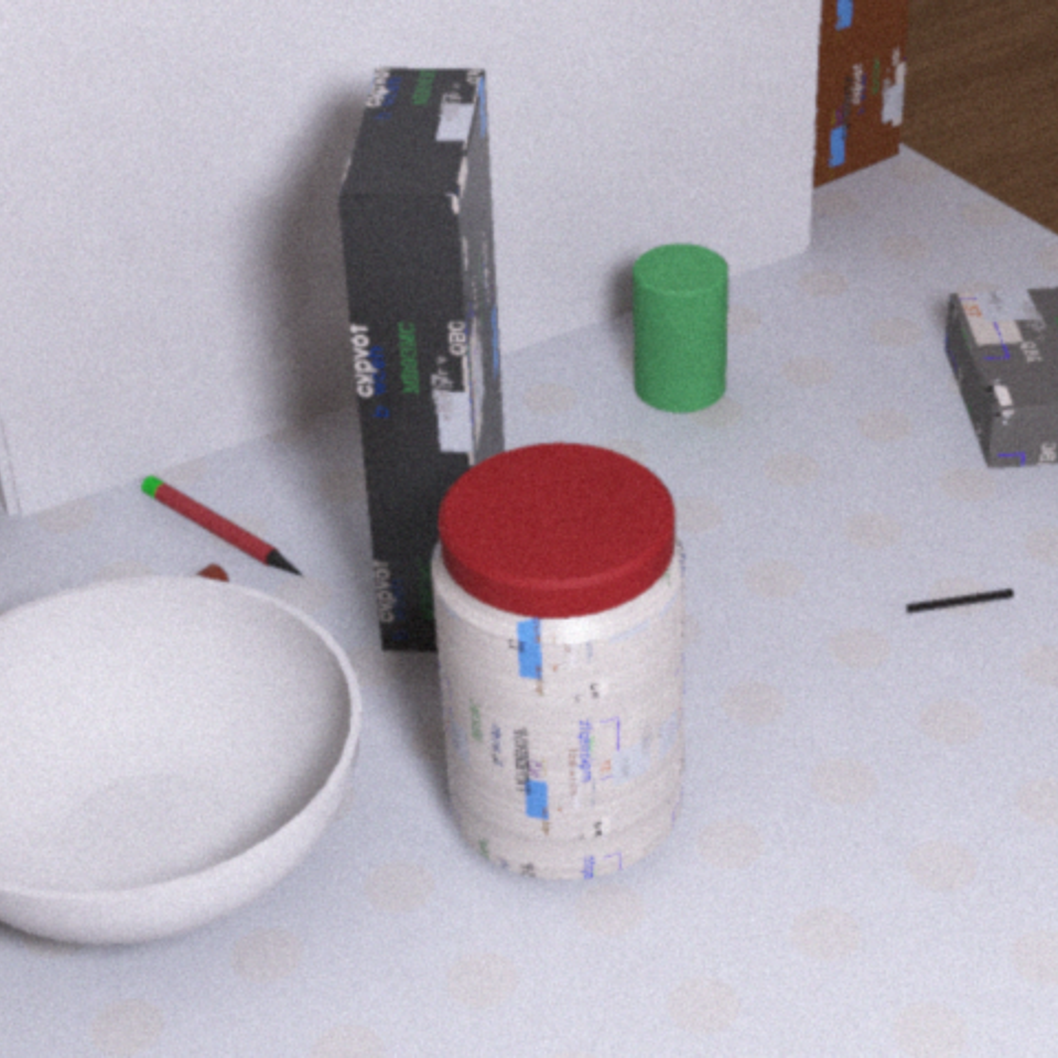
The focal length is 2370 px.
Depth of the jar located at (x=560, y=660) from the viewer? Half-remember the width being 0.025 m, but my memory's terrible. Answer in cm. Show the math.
Real size ≈ 7.4 cm
Edge pixels: (439, 661), (684, 661)
Apparent size = 684 − 439 = 245 px
Depth = focal length × real size / apparent size = 2370 × 7.4 / 245 = 71.6 cm
